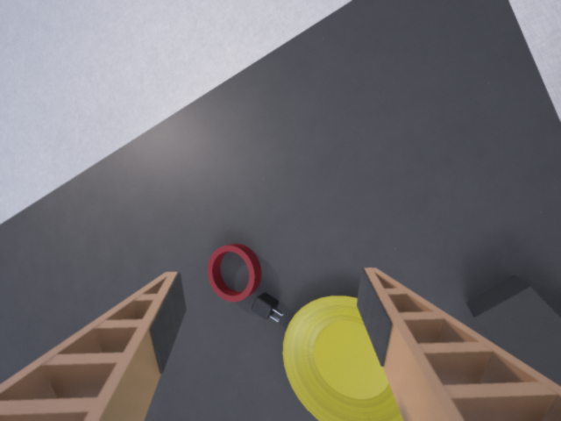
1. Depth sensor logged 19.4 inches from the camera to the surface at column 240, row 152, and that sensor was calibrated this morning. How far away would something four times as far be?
77.6 inches
